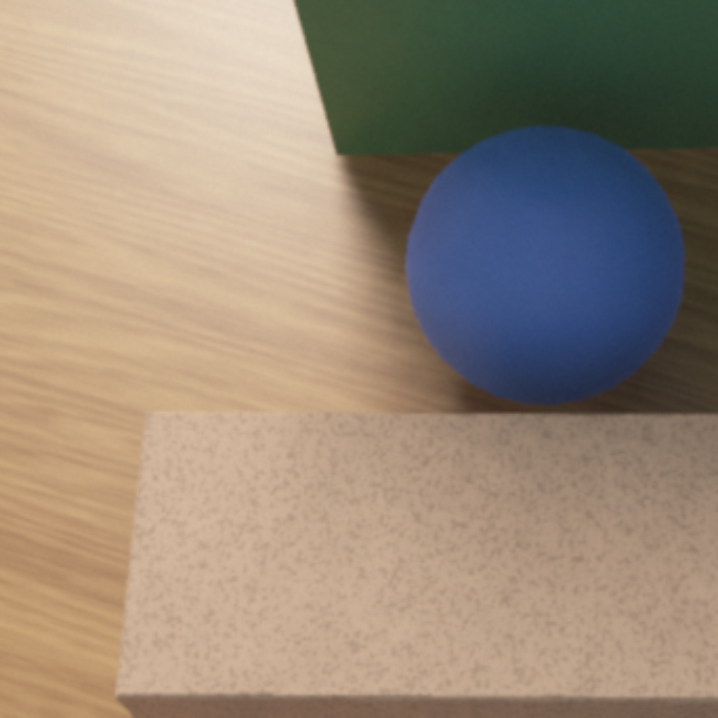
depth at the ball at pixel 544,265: 0.494 m
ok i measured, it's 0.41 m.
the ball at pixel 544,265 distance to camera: 0.41 m
